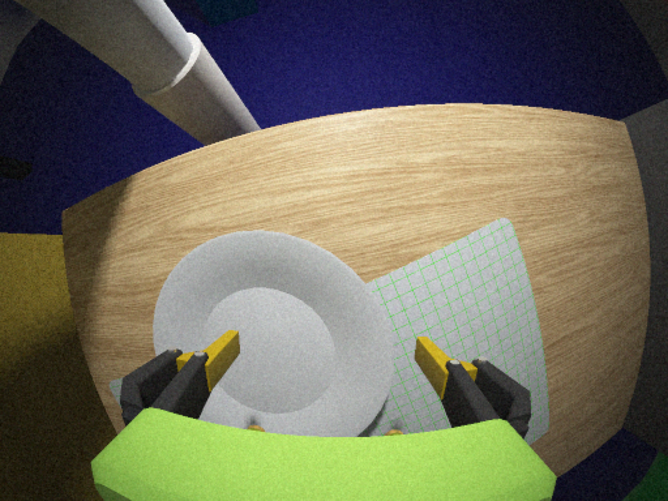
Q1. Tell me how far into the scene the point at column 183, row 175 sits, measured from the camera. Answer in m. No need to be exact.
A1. 0.21 m.

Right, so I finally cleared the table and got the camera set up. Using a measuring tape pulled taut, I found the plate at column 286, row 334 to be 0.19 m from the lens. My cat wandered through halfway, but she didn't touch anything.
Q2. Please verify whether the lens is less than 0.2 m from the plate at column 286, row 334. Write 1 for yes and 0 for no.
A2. 1

